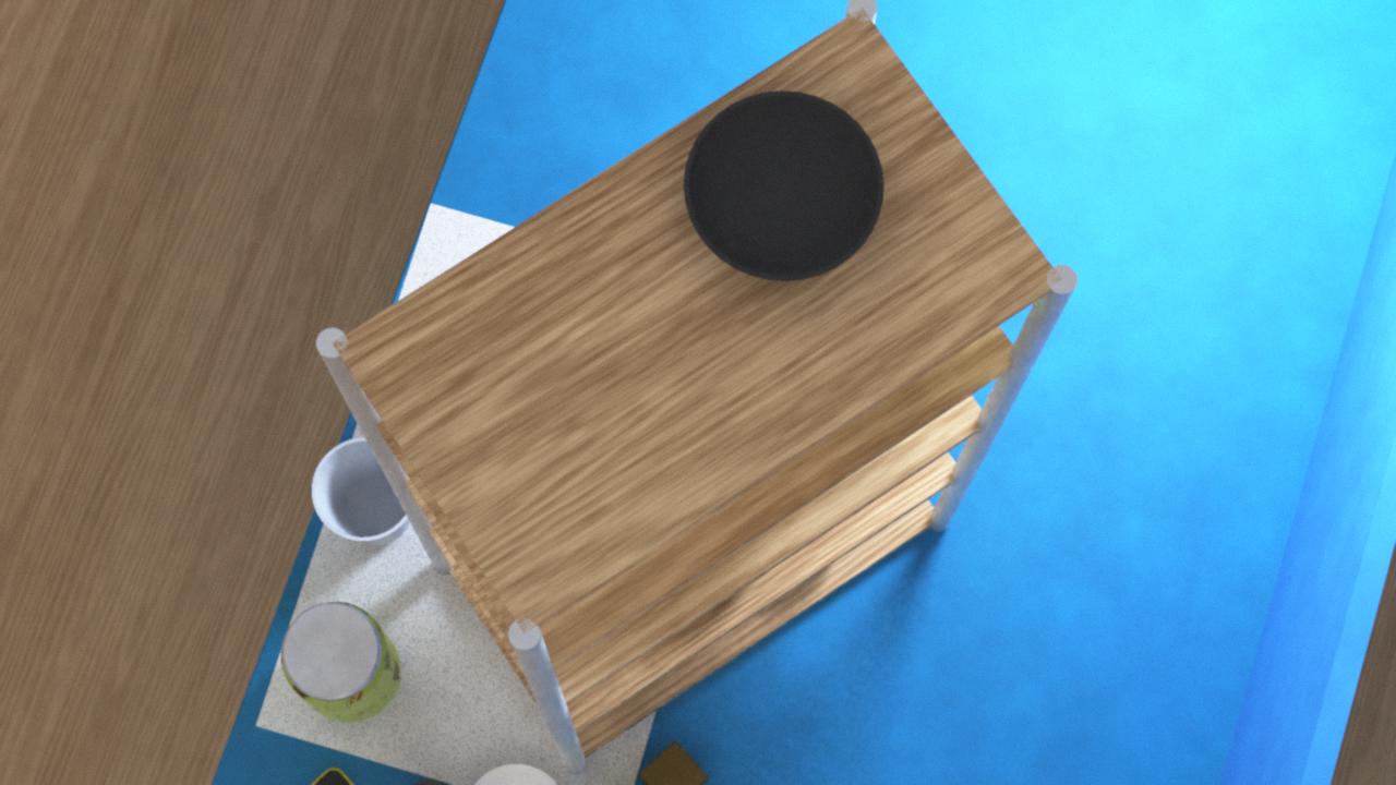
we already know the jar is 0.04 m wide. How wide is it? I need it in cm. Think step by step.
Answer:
Physical span ≈ 4.0 cm, as given
No estimate is needed, so the answer is 4.0 cm.
